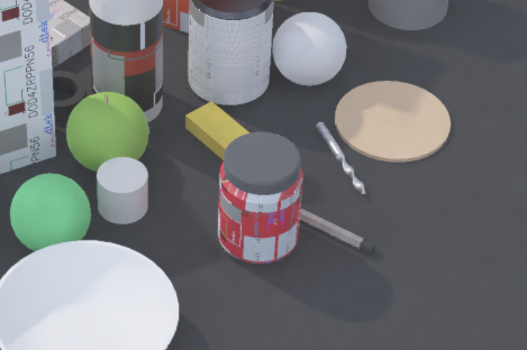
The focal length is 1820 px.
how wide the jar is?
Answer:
Just about 0.06 metres.
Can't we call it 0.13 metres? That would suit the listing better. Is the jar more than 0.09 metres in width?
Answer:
no
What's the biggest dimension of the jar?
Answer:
My estimate is 0.11 metres.
